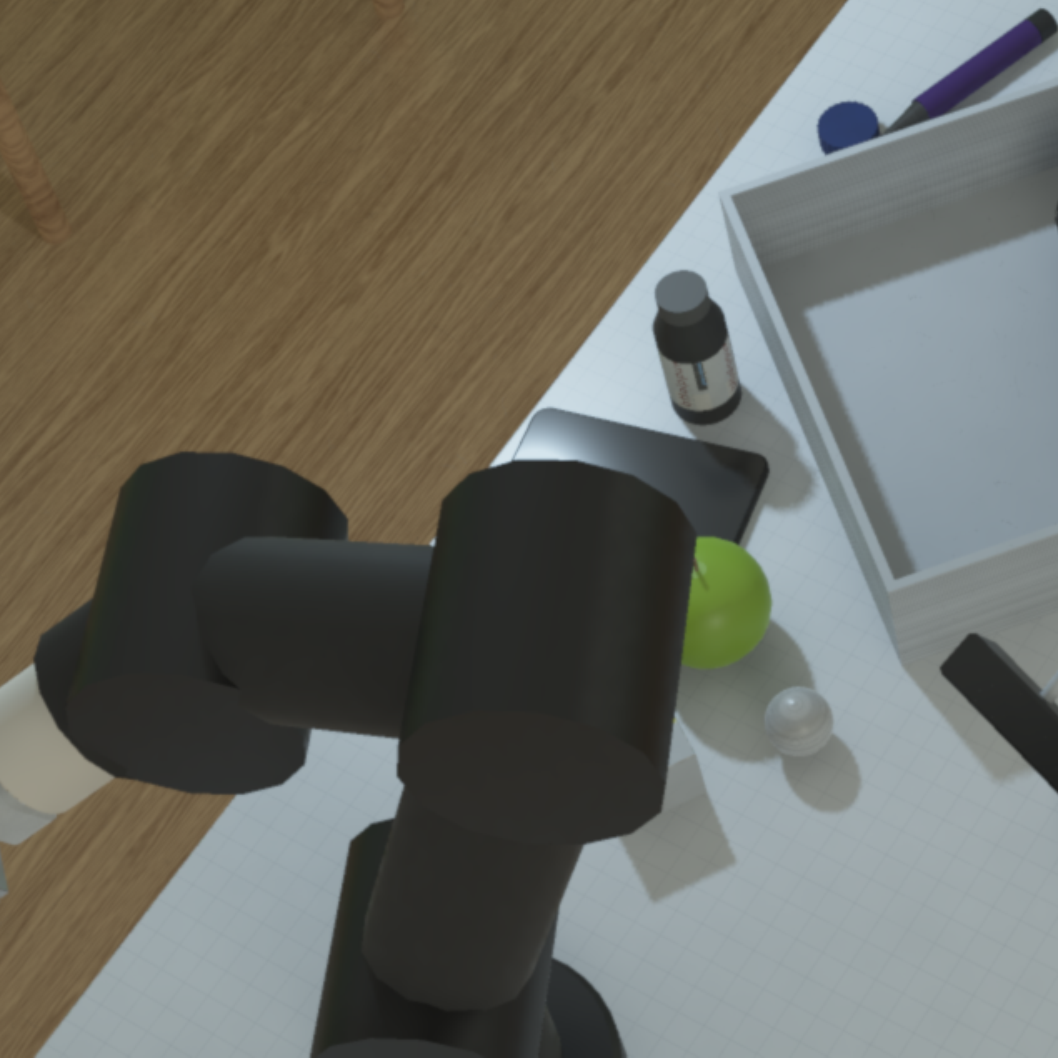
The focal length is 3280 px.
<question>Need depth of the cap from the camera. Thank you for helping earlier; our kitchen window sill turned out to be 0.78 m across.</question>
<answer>2 m</answer>
